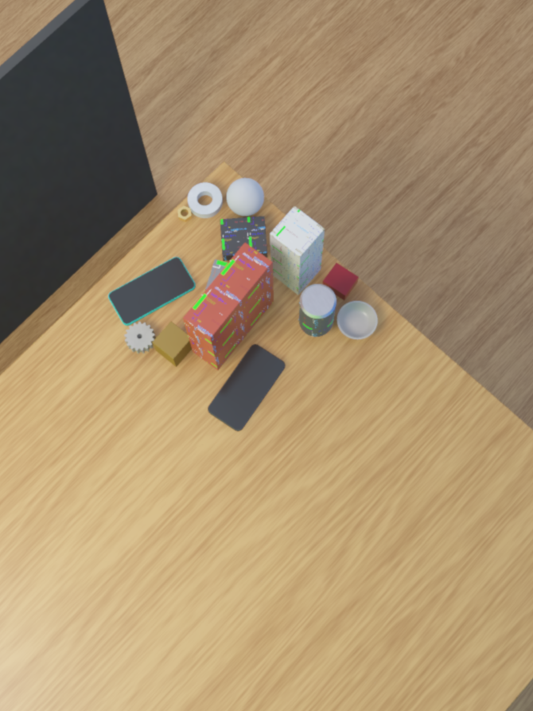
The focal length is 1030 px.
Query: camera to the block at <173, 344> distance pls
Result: ~1.9 m
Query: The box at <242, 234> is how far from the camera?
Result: ~1.99 m
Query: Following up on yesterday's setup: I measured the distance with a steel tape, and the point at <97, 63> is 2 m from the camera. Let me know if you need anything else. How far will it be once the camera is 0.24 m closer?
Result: 1.76 m
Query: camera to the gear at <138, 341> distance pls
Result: ~1.89 m
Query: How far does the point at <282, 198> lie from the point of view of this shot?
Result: ~2.66 m
